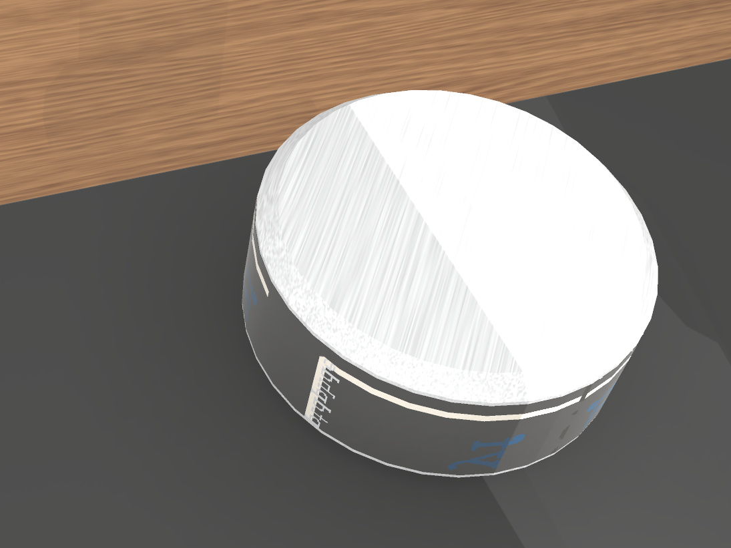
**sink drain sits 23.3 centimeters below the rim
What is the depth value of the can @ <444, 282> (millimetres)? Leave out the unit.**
248

